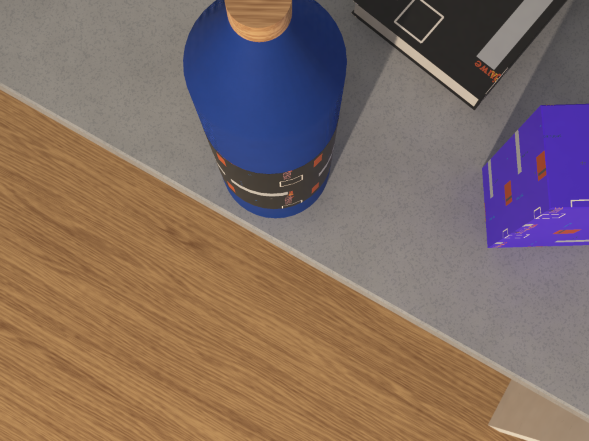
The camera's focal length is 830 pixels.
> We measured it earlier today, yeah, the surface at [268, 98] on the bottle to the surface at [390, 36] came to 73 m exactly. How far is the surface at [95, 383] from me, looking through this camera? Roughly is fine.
1.25 m.
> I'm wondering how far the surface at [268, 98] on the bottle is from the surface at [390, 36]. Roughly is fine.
About 0.3 m, going by the photo. Is 73 m a typo?
